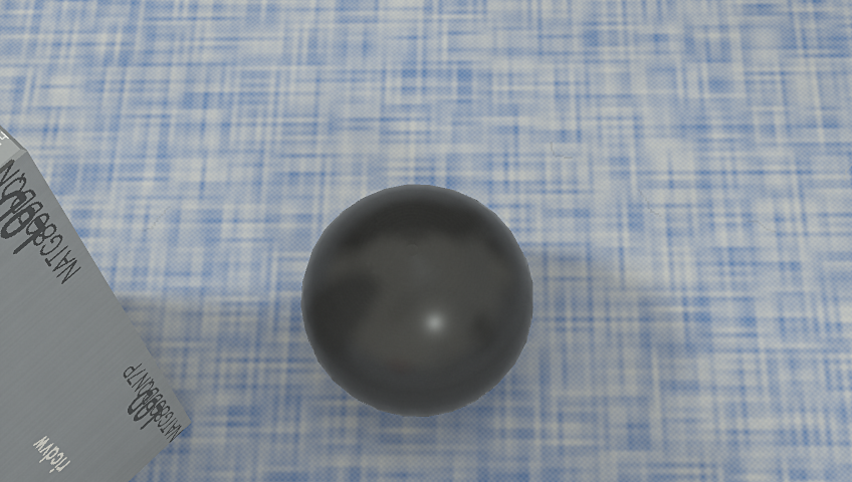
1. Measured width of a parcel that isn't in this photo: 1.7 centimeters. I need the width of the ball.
Approximately 6.4 centimeters.
